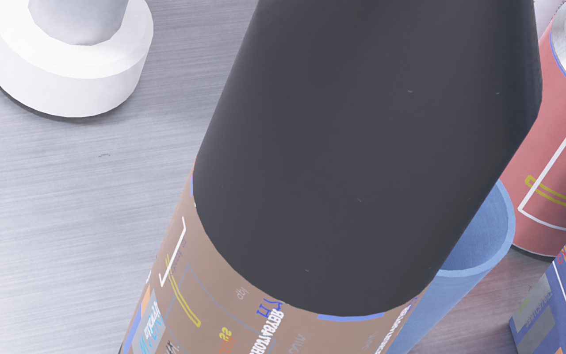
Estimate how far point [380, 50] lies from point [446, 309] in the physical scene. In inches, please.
9.3 inches
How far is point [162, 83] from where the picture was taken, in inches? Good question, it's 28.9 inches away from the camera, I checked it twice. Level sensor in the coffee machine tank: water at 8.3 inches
28.9 inches
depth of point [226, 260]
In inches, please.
19.2 inches
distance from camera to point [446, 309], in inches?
25 inches
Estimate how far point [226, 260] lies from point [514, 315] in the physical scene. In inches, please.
9.7 inches
